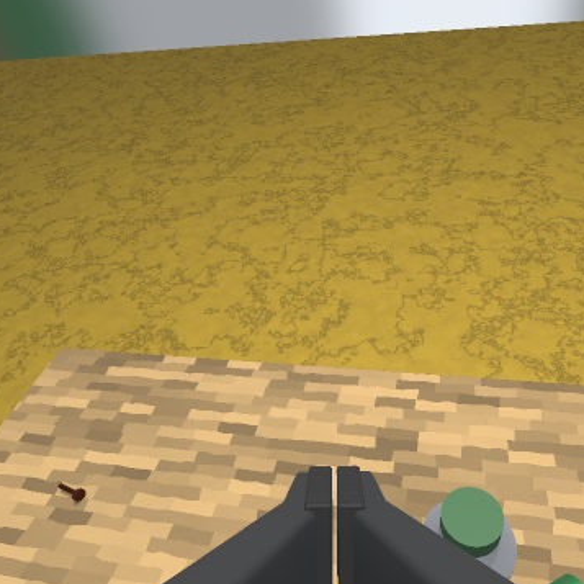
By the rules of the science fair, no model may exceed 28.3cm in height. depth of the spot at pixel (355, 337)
The z-distance from the camera to the spot at pixel (355, 337) is 155.9cm.
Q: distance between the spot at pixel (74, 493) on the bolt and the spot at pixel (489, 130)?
Measured in 3D, the distance from the spot at pixel (74, 493) on the bolt to the spot at pixel (489, 130) is 264.8cm.
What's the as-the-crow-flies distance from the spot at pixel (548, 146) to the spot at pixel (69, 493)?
As the crow flies, the spot at pixel (548, 146) to the spot at pixel (69, 493) is 251.9cm.
